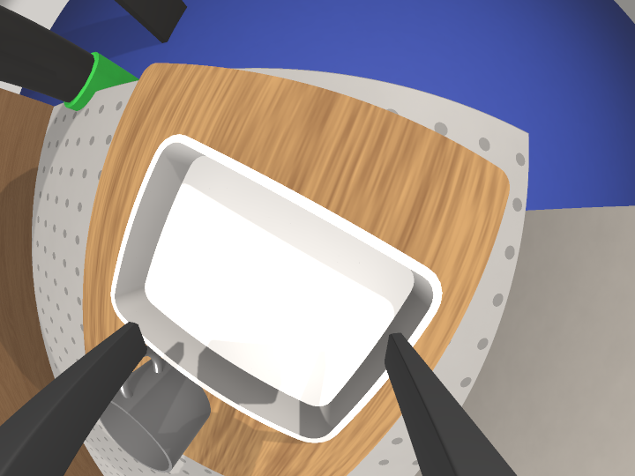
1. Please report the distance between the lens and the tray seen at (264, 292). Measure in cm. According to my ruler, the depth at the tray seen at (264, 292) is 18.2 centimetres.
18.2cm
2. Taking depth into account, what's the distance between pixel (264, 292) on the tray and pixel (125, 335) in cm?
11.3cm
